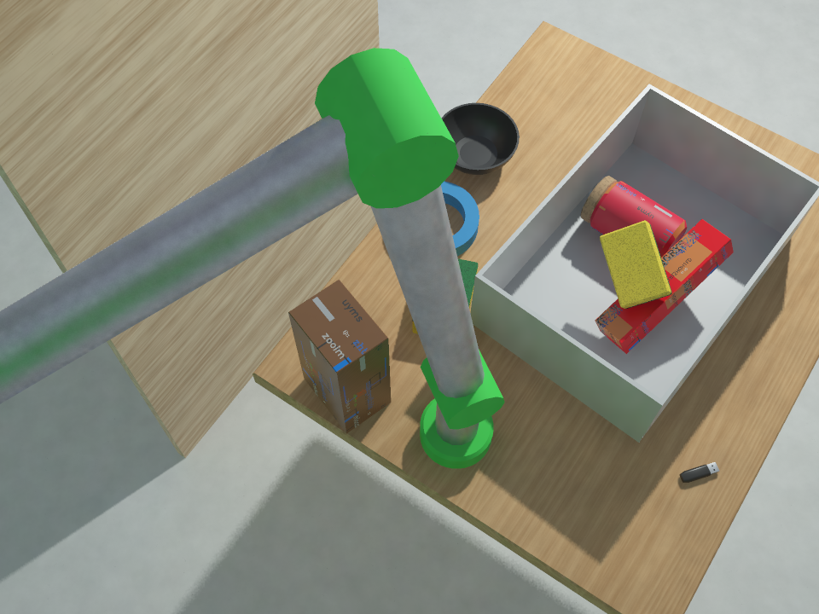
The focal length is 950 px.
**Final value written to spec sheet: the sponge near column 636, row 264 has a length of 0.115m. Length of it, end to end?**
It's 0.115m, as stated.

